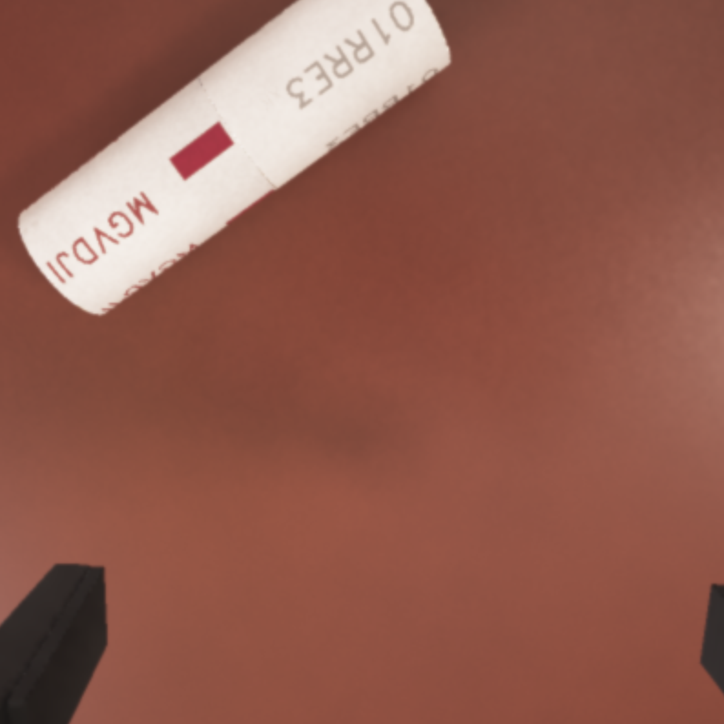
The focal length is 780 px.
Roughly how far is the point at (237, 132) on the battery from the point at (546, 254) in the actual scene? Looks like 58 millimeters.
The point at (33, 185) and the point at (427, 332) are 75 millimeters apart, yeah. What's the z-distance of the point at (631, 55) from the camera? 132 millimeters.
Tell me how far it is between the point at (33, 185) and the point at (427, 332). The answer is 75 millimeters.
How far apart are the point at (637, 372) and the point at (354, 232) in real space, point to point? It comes to 57 millimeters.
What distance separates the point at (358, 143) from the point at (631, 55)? 47 millimeters
